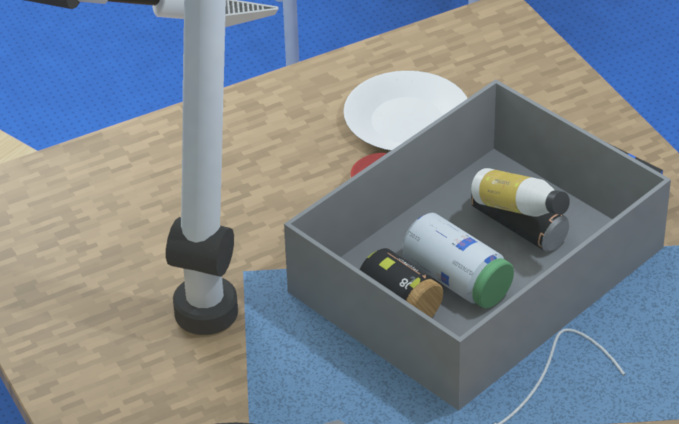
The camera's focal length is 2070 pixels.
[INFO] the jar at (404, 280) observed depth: 2.6 metres.
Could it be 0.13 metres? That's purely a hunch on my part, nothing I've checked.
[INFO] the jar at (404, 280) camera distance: 2.6 metres.
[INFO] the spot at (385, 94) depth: 2.97 metres.
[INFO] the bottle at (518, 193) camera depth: 2.64 metres.
